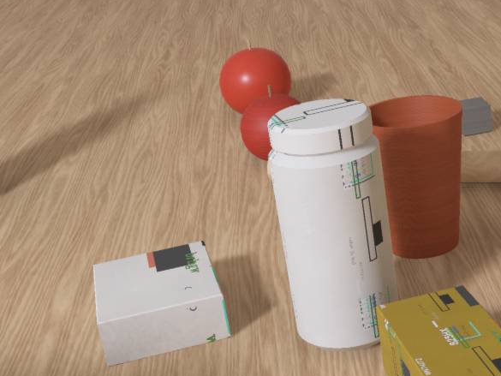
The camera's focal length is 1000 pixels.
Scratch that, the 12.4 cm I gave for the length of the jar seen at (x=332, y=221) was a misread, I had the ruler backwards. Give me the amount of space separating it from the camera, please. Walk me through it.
Real size ≈ 14.0 cm
Edge pixels: (316, 100), (352, 350)
Size in the image = √((352 − 316)² + (350 − 100)²) = 253 px
Distance = focal length × real size ÷ size in the image = 1000 × 14.0 ÷ 253 = 55.3 cm
